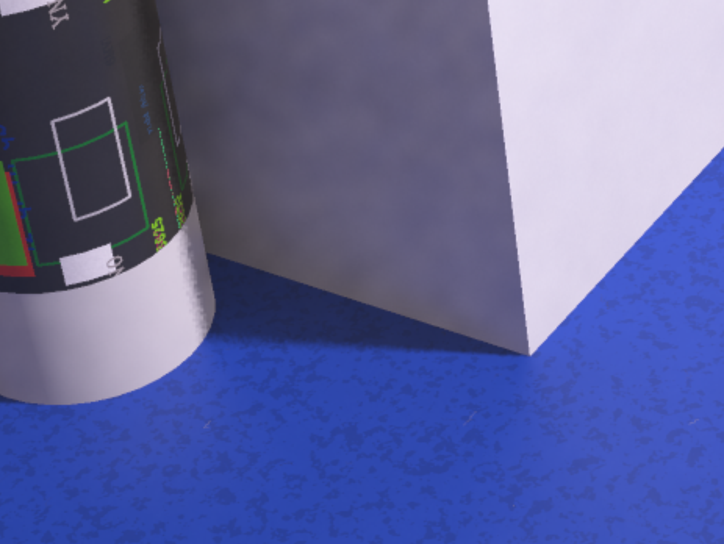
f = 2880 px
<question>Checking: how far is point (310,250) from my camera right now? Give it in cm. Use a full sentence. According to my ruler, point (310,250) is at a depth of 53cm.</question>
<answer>Relative to the camera, point (310,250) sits at a depth of 53 centimeters.</answer>
